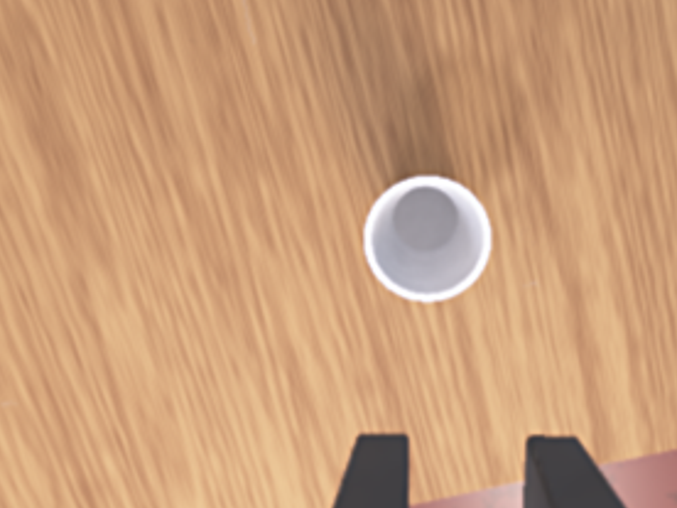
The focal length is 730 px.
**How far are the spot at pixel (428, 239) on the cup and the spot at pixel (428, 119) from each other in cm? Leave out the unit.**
7.7

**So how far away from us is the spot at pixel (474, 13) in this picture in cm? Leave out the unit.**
45

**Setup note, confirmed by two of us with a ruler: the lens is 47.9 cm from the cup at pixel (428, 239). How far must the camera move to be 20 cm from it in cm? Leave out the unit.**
27.9

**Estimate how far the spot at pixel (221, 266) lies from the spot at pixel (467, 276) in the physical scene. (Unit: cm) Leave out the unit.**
17.8

